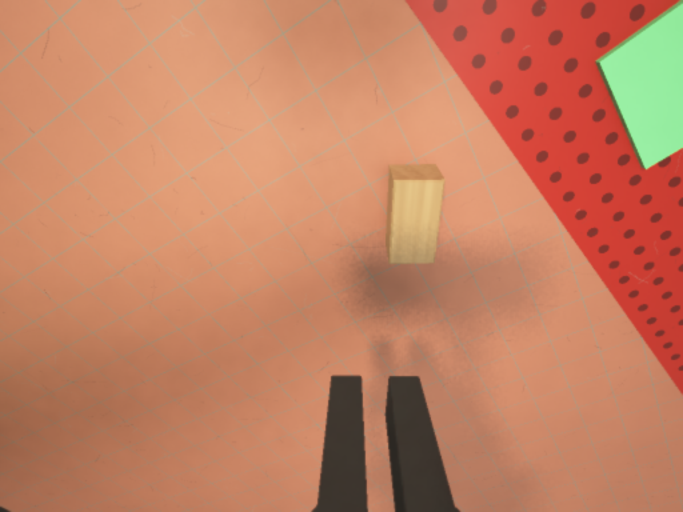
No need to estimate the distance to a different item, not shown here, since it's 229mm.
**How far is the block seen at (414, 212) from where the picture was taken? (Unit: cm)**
15.7 cm

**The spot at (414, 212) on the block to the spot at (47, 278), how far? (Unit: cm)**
19.2 cm

